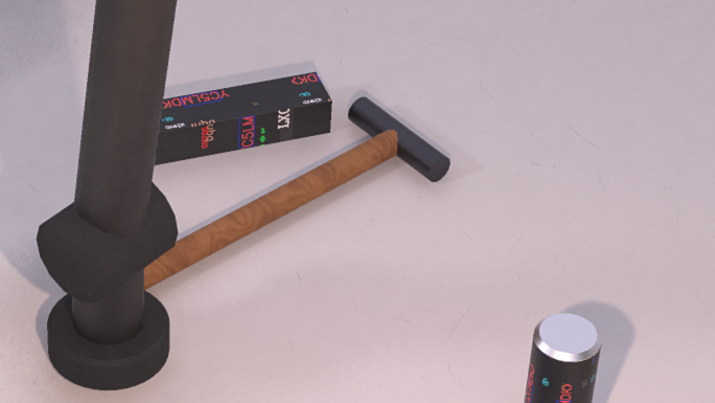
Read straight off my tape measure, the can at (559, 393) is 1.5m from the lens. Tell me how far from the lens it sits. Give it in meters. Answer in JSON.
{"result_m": 1.5}
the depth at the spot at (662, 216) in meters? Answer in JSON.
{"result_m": 1.7}
